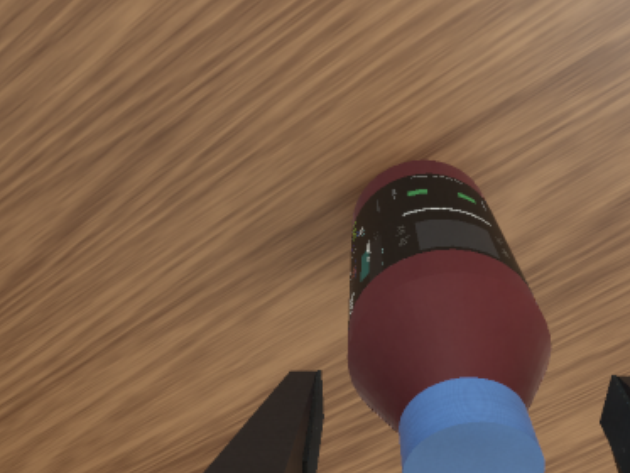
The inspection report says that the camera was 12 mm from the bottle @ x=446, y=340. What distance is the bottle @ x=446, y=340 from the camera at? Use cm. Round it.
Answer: 12 mm can't be right. It looks like about 12 cm.
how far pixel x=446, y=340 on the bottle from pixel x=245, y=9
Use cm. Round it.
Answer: It comes to 13 cm.
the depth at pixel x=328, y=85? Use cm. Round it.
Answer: Maybe 20 cm.
